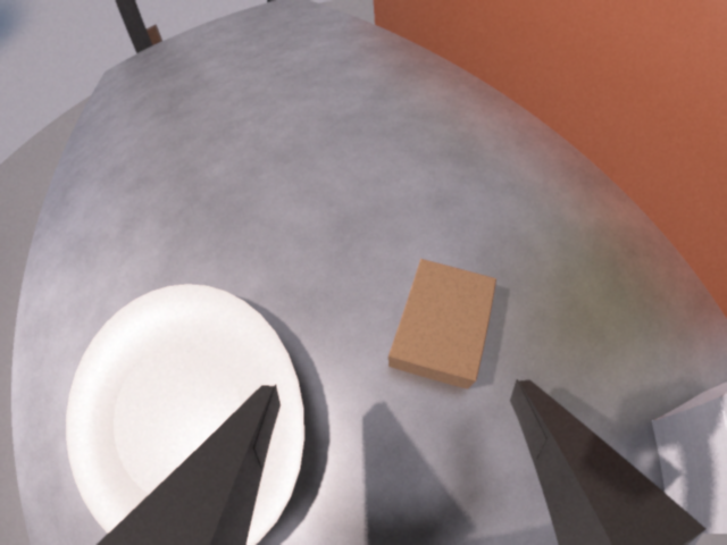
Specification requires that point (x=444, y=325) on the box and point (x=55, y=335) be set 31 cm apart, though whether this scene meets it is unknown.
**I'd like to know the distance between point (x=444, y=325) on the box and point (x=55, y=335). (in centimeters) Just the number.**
32.7

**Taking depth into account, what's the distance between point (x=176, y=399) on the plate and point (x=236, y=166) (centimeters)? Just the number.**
21.7

